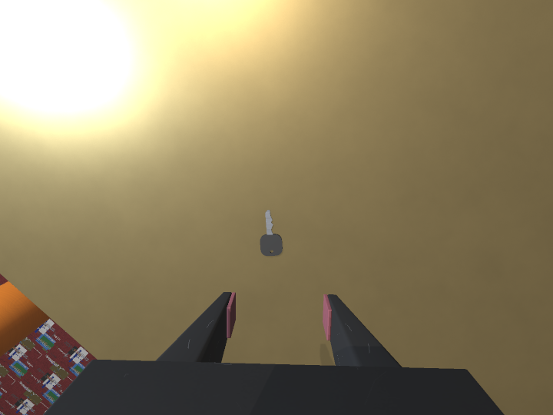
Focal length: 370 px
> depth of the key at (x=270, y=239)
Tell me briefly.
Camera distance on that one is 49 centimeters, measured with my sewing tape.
Relative to the camera, the key at (x=270, y=239) sits at a depth of 49 centimeters.
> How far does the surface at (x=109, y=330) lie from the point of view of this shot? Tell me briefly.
The range from the camera to the surface at (x=109, y=330) is 53.2 centimeters.
